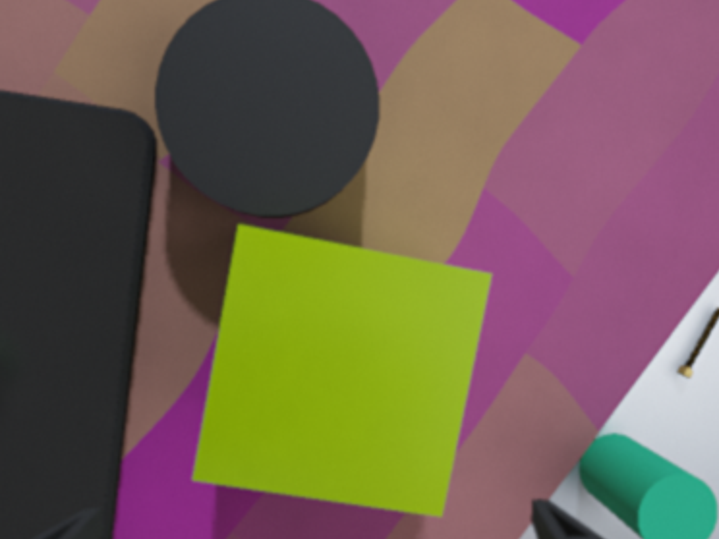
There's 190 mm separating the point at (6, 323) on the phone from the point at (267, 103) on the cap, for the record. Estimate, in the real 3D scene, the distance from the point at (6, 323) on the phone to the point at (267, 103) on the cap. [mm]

It comes to 190 mm.

